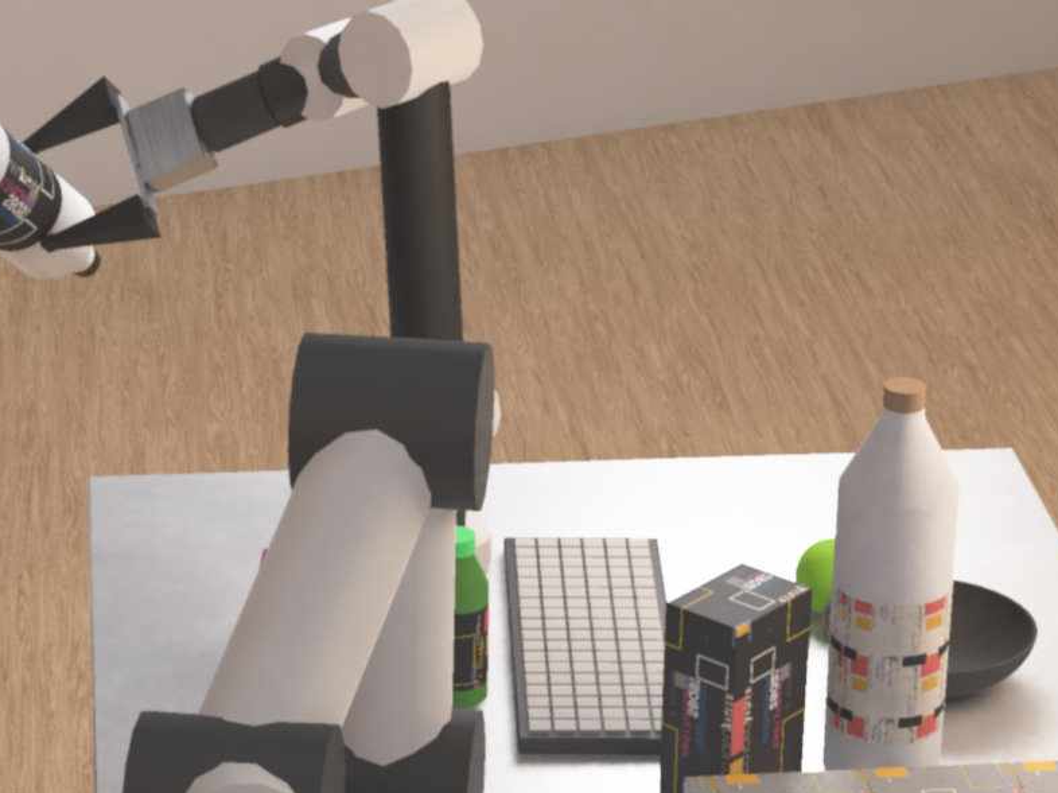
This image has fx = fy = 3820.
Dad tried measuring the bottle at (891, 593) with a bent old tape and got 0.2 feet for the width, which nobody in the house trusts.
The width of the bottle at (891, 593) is 0.3 feet.
